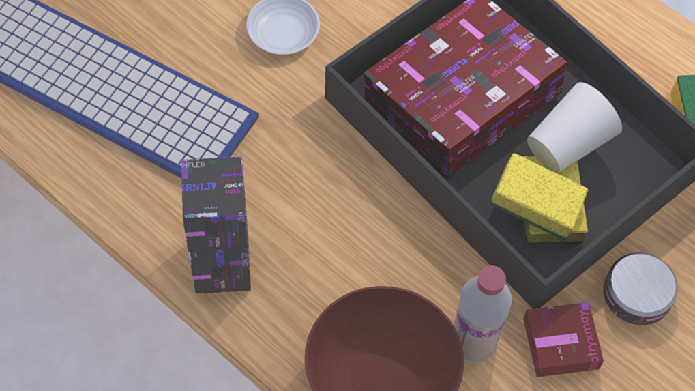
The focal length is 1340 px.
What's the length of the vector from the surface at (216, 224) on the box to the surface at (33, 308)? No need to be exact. 1.2 meters
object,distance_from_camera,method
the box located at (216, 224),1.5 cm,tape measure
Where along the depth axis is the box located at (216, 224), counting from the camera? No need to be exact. That 1.5 cm doesn't fit this picture. I'd estimate 1.5 meters.
